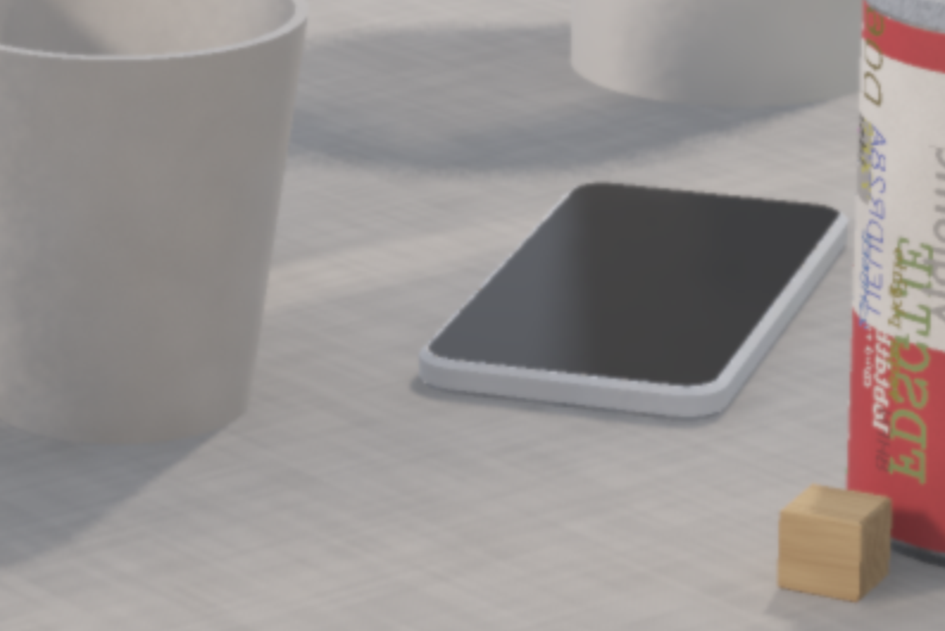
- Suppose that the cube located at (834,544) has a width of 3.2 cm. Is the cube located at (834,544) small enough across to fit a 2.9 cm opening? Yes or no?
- no
